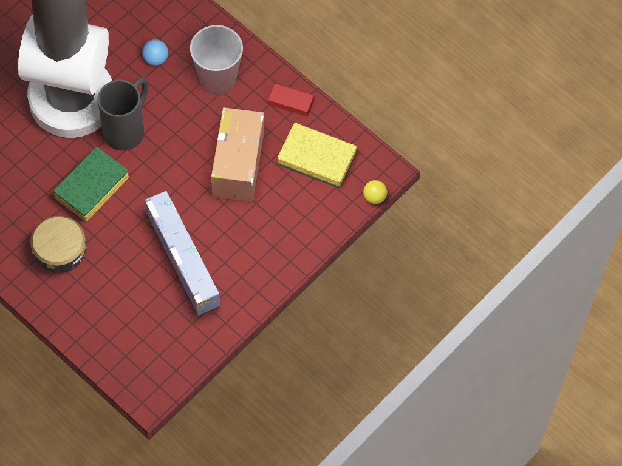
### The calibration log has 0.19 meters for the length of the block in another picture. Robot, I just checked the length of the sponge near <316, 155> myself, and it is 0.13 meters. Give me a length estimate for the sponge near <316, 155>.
No need to estimate: it's 0.13 meters.

